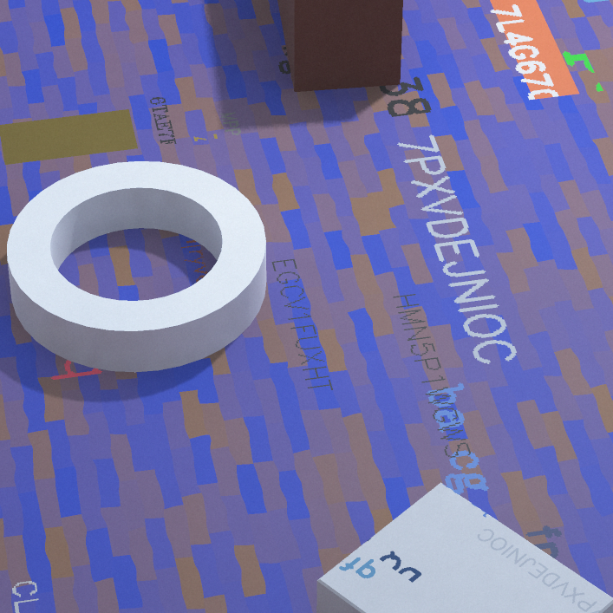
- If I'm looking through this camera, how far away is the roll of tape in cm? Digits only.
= 101.6
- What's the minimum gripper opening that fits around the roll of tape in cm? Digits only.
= 11.2
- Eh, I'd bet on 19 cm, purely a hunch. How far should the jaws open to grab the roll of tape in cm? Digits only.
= 11.2
